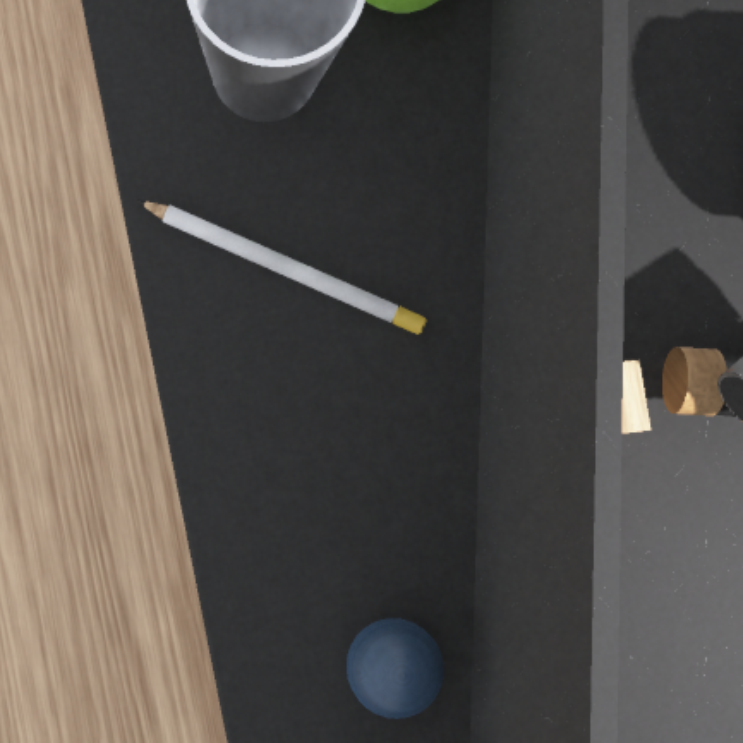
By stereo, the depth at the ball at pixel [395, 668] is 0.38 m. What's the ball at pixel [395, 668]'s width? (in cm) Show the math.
Distance from the camera = 38.0 cm (given)
Edges: (359, 633), (430, 703)
Apparent span = sqrt((430 - 359)**2 + (703 - 633)**2) = 100 px
Focal length ~ 1160 px
Actual span = distance from the camera * apparent span / focal length = 38.0 * 100 / 1160 = 3.3 cm
